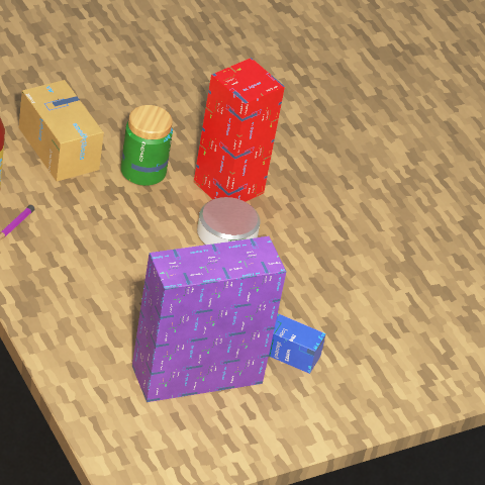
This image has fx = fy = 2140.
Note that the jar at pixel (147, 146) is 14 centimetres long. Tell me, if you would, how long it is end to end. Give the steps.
Real size ≈ 14.0 cm (given)
So the length is 14.0 cm.
